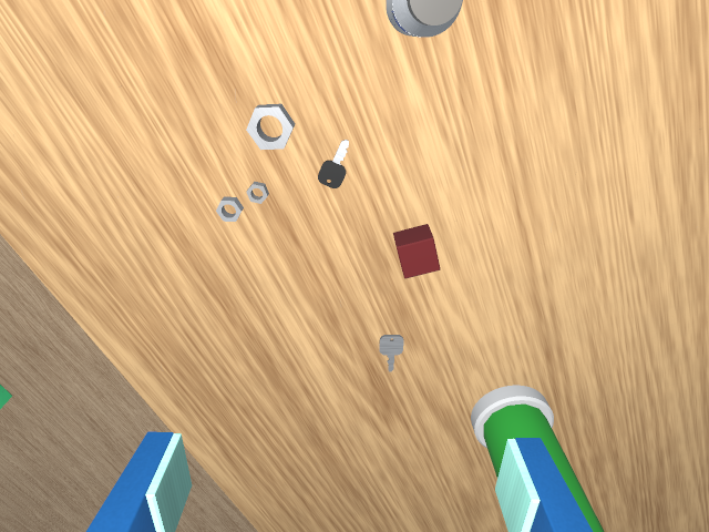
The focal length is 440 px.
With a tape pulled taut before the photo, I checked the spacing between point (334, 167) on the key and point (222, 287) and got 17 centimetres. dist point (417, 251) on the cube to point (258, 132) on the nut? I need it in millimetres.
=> 169 millimetres.
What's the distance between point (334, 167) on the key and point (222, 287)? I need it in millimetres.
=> 170 millimetres.
